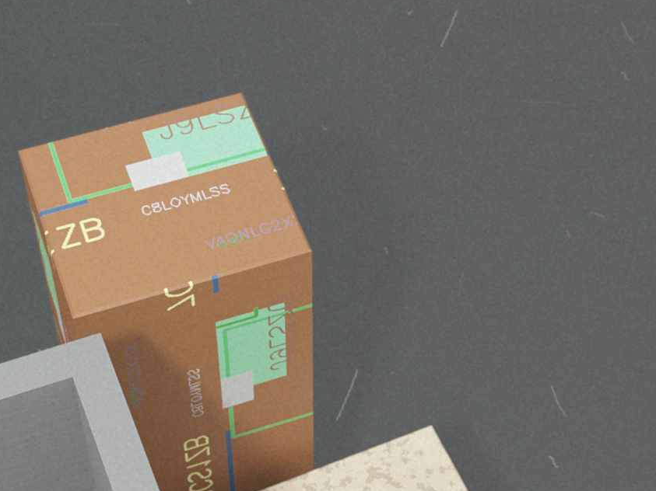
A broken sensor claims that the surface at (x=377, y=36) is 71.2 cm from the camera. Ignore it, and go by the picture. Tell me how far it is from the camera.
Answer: 83.6 cm
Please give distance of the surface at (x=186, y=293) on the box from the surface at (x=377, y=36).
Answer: 36.1 cm
